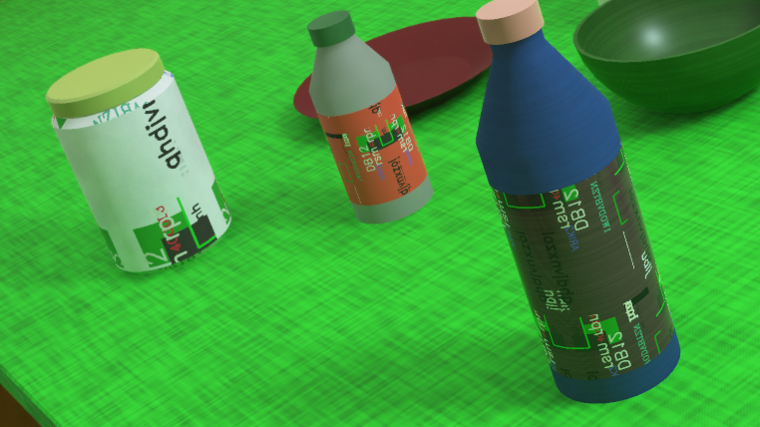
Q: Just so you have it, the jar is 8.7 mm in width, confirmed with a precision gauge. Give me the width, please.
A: I think there's been a mix-up: it looks like 8.7 cm, not 8.7 mm.
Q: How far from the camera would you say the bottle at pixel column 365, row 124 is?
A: ~97.8 cm
